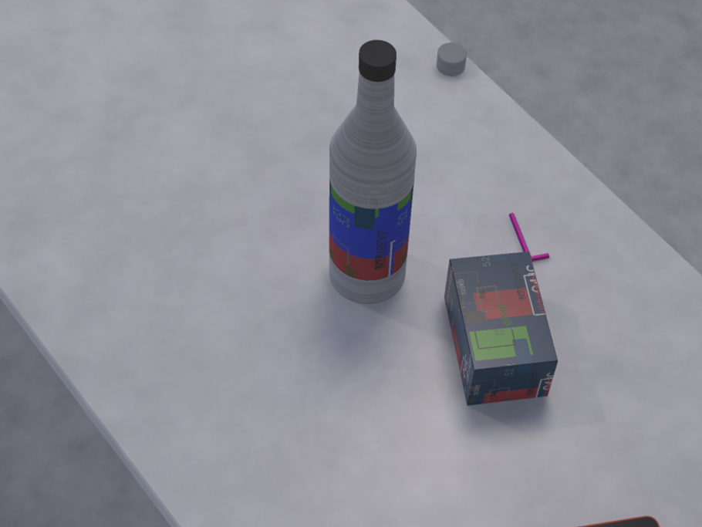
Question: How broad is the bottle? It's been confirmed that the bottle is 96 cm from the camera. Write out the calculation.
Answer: Depth ≈ 96.0 cm (your figure)
Opposite edges: (329, 171), (414, 171)
Span in the image = 414 - 329 = 85 px
Focal length ≈ 1250 px
True span = depth · span in the image / focal length = 96.0 · 85 / 1250 = 6.5 cm
